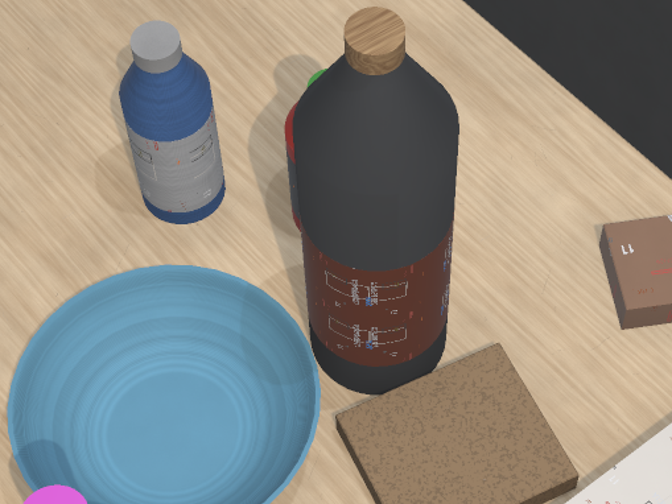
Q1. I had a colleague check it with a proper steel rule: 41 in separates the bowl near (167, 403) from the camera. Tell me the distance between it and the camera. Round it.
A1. 41 in

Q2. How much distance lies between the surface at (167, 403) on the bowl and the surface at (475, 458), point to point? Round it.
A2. 8 in

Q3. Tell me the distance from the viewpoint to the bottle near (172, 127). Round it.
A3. 40 in

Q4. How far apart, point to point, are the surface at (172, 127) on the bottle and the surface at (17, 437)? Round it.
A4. 8 in

